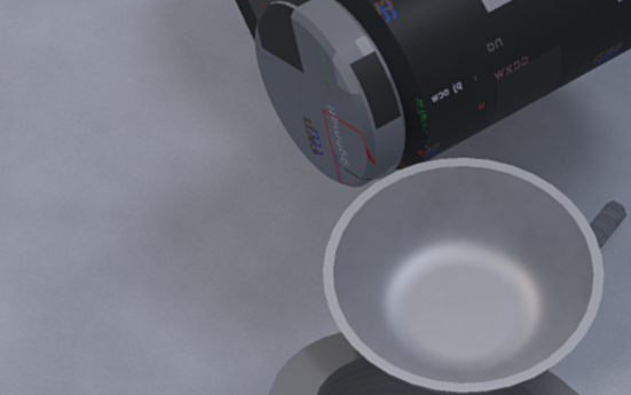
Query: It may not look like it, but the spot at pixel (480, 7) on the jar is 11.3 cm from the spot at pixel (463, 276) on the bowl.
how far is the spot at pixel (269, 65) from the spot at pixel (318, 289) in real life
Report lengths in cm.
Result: It comes to 11.3 cm.
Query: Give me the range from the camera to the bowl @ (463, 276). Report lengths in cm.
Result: 123.6 cm from the camera.
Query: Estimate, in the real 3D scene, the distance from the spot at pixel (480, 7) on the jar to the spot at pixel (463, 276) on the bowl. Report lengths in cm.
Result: Based on your figure, 11.3 cm.
